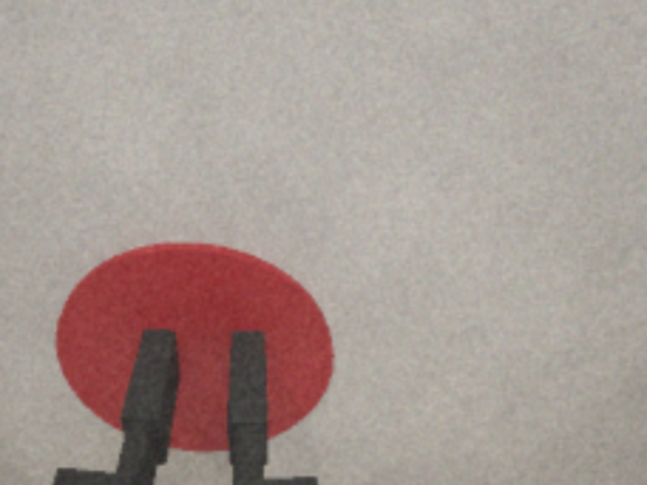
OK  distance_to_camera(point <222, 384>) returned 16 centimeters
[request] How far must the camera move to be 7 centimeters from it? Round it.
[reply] 9 centimeters
